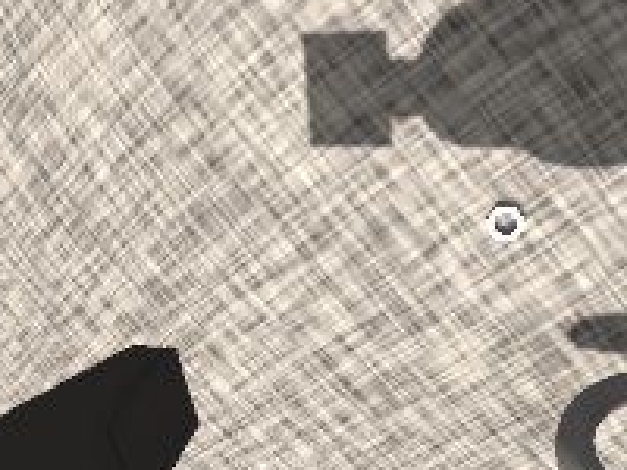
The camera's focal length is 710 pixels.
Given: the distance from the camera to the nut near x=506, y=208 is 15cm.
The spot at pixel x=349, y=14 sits 14.7cm from the camera.
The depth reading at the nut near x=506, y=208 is 15cm.
